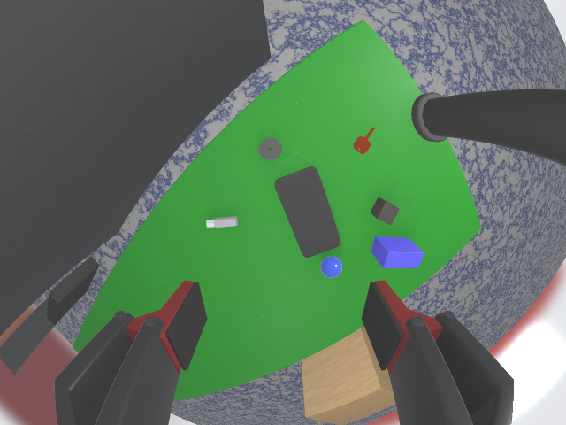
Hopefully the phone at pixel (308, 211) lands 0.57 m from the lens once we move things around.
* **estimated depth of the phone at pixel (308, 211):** 0.37 m
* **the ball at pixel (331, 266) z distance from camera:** 0.37 m
